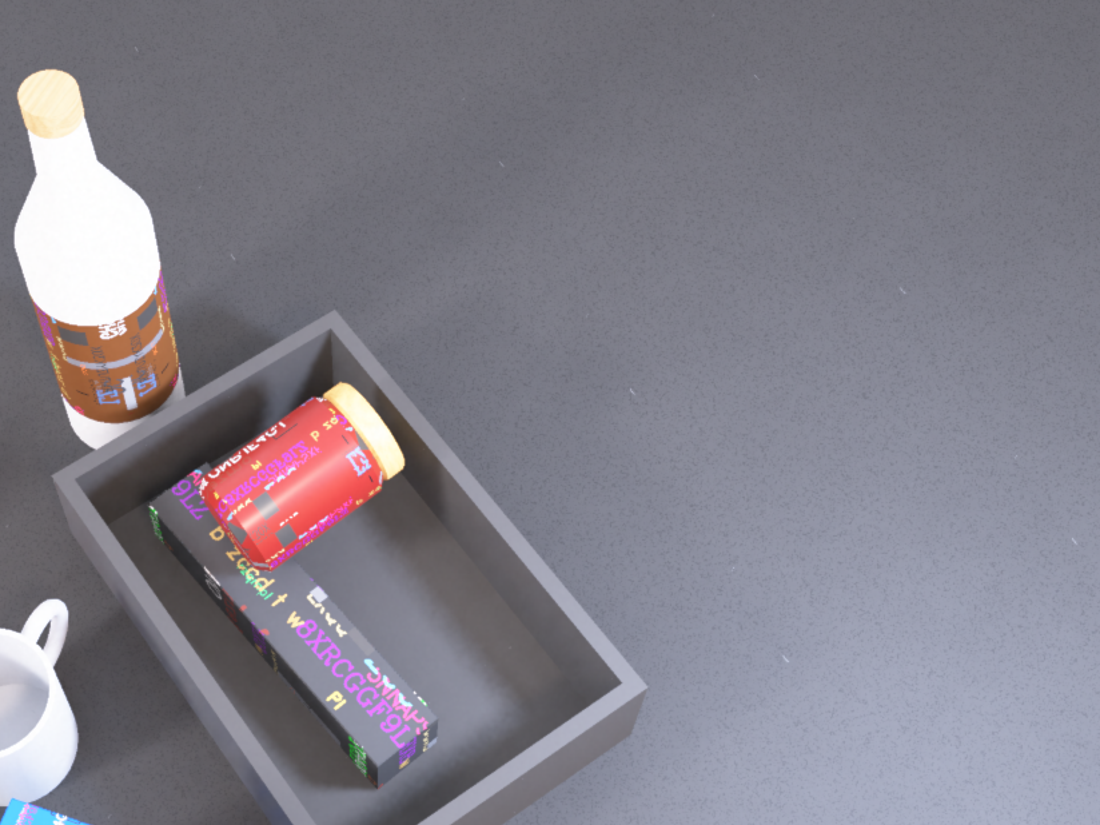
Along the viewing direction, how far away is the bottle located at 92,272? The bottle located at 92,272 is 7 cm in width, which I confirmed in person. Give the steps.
True size ≈ 7.0 cm (given)
Edge pixels: (25, 273), (153, 233)
Size in pixels = sqrt((153 - 25)^2 + (273 - 233)^2) = 134 px
Focal length ≈ 1740 px
Distance = focal length * true size / size in pixels = 1740 * 7.0 / 134 = 90.9 cm
